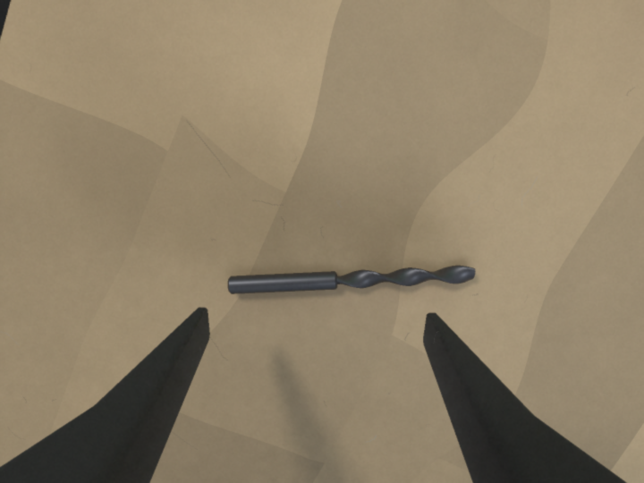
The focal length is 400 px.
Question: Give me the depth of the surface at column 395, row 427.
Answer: Roughly 6 inches from the viewpoint.

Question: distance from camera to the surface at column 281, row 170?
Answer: I'd say 5.4 inches.

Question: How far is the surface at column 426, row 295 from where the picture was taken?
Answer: Close to 5.6 inches.

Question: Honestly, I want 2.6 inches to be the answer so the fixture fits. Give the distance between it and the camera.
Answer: 5.6 inches.

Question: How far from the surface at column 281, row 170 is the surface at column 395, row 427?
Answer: Straight line: 4.1 inches.

